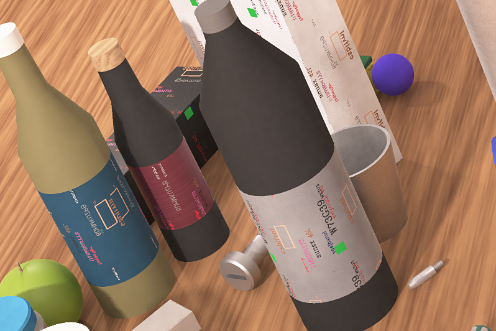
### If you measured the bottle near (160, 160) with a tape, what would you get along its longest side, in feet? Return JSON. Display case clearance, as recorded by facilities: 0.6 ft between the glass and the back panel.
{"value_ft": 0.8}

